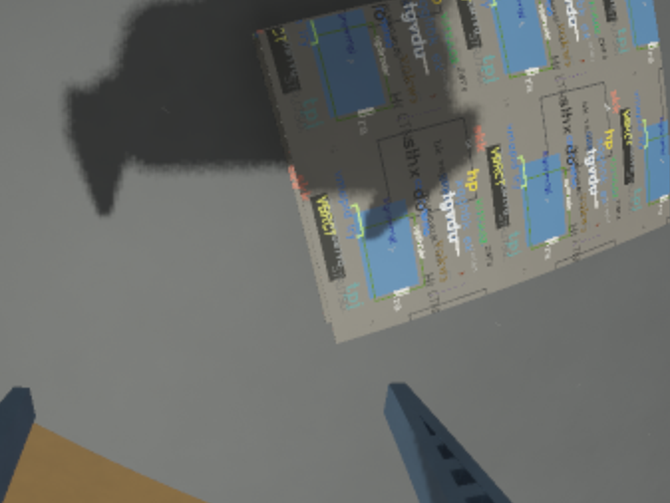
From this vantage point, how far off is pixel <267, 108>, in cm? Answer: 19.6 cm
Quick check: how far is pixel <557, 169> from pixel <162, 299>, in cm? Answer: 16.7 cm
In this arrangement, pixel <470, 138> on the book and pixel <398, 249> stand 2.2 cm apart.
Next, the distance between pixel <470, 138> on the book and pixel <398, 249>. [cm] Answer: 2.2 cm
